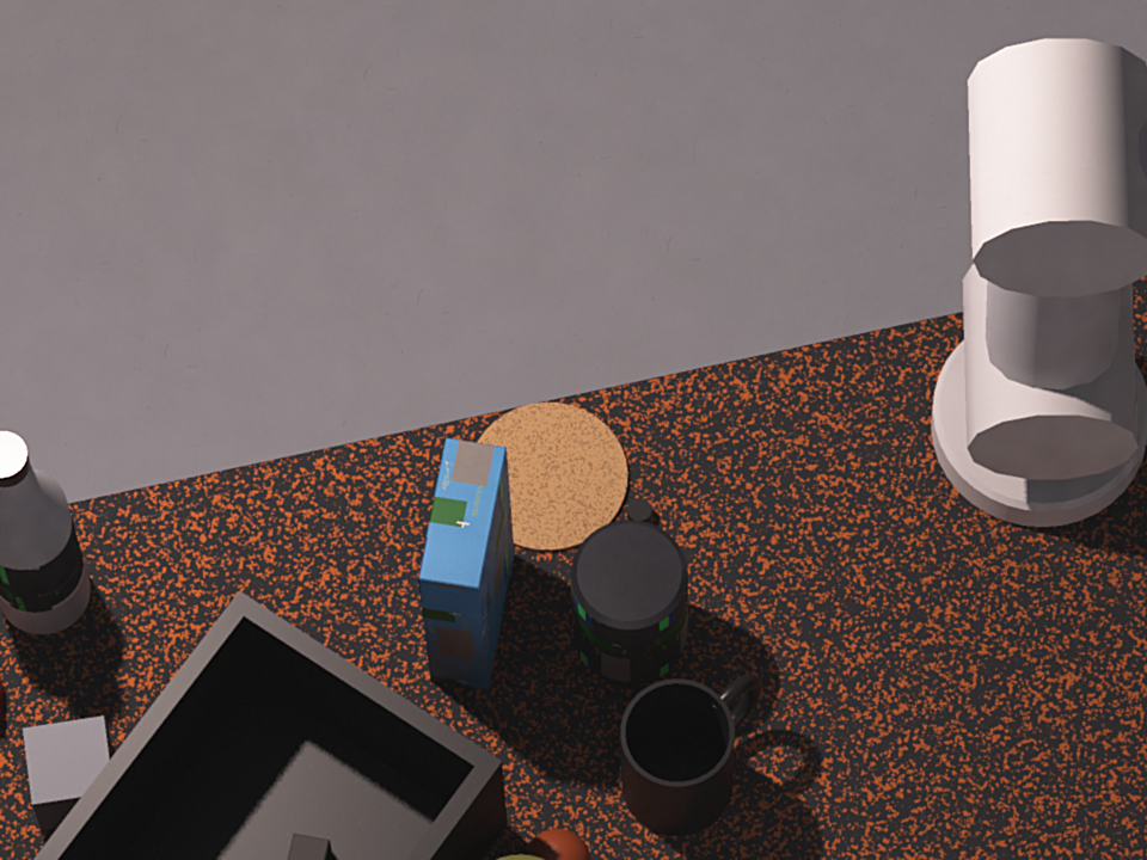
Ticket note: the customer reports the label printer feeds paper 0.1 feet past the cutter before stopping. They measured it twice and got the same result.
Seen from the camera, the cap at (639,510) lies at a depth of 11.2 feet.
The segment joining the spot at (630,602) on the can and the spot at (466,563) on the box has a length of 0.4 feet.
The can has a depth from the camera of 10.7 feet.
